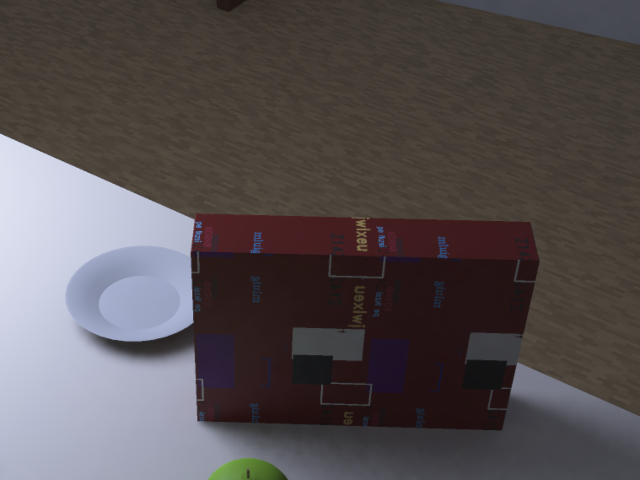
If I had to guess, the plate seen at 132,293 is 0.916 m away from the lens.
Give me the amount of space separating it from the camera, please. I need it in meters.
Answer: 1.234 m.
